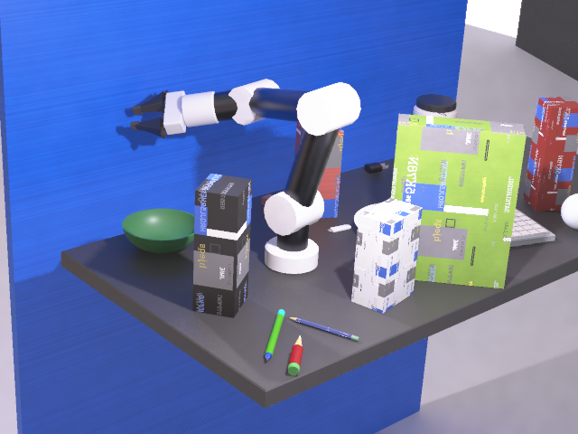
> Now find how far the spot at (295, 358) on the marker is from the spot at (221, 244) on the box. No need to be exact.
0.2 m
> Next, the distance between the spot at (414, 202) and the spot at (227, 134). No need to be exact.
0.6 m
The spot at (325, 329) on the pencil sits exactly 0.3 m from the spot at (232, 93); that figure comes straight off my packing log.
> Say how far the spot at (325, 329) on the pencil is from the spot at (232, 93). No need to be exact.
0.3 m
